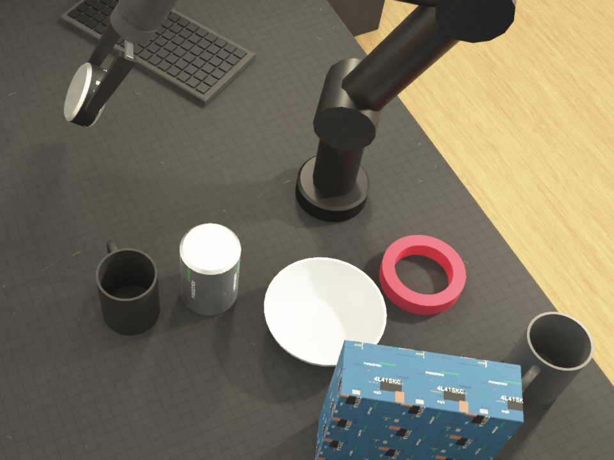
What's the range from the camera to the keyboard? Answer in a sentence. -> The keyboard sits about 133.8 centimetres away.
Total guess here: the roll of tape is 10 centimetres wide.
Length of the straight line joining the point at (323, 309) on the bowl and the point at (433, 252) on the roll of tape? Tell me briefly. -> Somewhere around 17.3 centimetres.
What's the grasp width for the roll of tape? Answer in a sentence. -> I'd estimate 10.6 centimetres.
